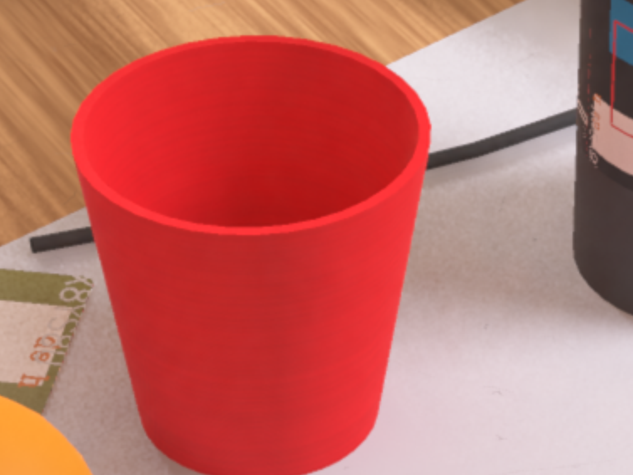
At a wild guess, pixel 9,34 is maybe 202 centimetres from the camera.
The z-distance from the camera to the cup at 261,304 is 88 centimetres.
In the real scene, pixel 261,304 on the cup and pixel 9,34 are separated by 25 centimetres, point to point.
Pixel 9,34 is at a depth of 110 centimetres.
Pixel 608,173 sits 96 centimetres from the camera.
